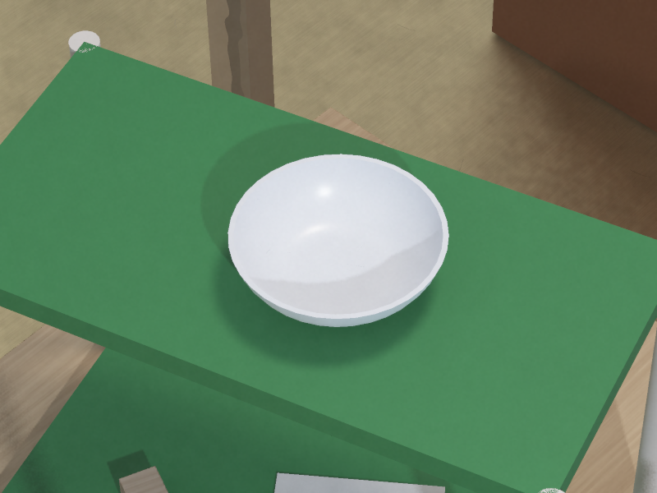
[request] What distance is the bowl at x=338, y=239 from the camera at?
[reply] 1.29 metres, roughly.
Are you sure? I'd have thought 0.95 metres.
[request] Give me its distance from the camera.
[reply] 1.29 metres from the camera.
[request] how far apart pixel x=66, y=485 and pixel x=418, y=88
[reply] ~1.41 metres
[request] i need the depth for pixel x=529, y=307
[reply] I'd say 1.26 metres.
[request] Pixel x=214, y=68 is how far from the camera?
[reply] About 2.47 metres from the camera.
